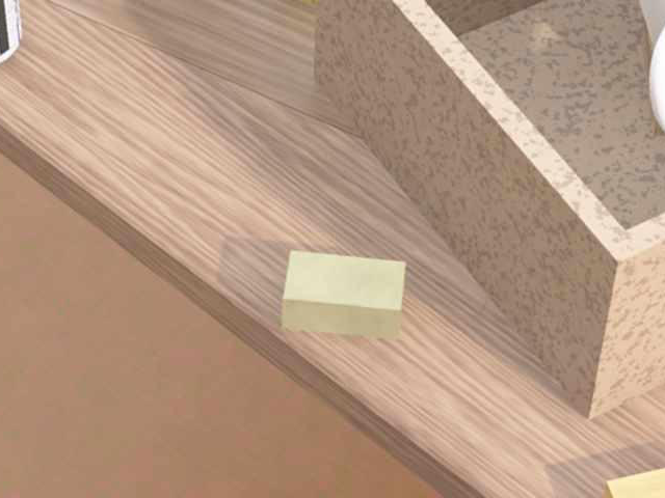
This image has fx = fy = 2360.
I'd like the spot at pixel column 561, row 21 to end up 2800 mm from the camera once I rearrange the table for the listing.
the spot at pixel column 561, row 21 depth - 1304 mm
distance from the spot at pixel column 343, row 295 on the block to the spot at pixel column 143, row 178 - 143 mm
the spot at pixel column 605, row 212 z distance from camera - 1061 mm
